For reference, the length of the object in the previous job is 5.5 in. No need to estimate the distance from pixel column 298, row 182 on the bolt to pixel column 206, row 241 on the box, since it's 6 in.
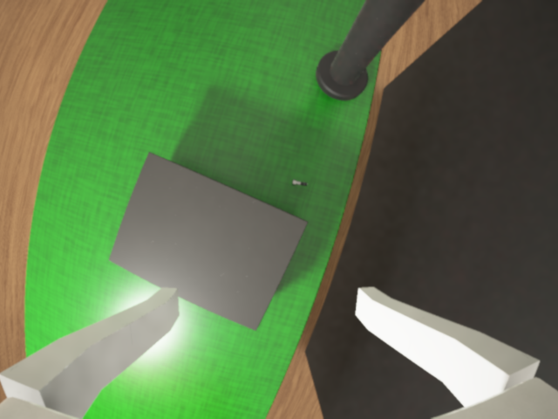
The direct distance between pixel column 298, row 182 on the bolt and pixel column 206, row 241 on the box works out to 6 in.
